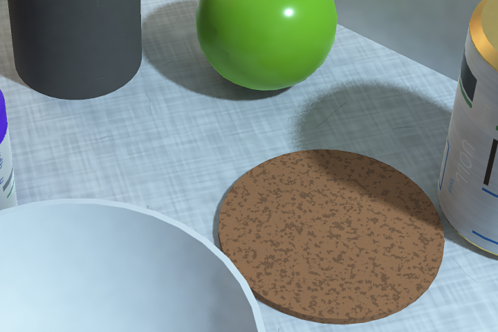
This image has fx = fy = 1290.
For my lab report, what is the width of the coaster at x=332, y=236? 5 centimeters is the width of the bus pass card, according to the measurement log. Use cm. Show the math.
Depth ≈ 59.6 cm
Opposite edges: (218, 236), (443, 236)
Size in pixels = 443 − 218 = 225 px
True size = depth × size in pixels / focal length = 59.6 × 225 / 1290 = 10.4 cm
